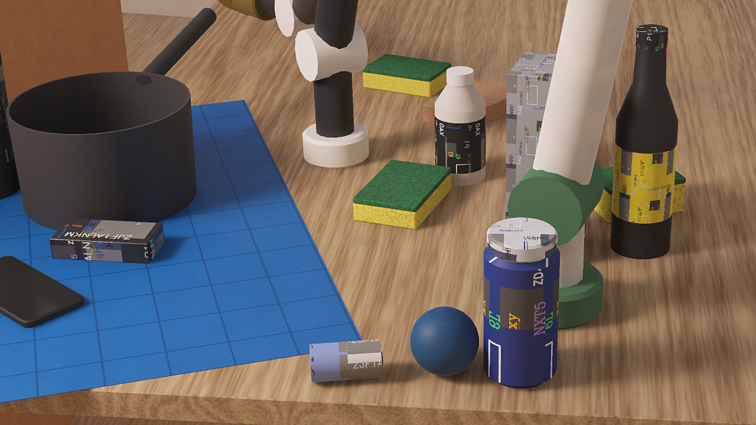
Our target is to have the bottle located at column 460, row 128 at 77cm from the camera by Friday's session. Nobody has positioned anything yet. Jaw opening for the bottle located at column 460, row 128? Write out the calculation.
Depth ≈ 150.8 cm
Edges: (434, 126), (485, 126)
Span in the image = 485 - 434 = 51 px
Focal length ≈ 1340 px
Actual span = depth * span in the image / focal length = 150.8 * 51 / 1340 = 5.7 cm
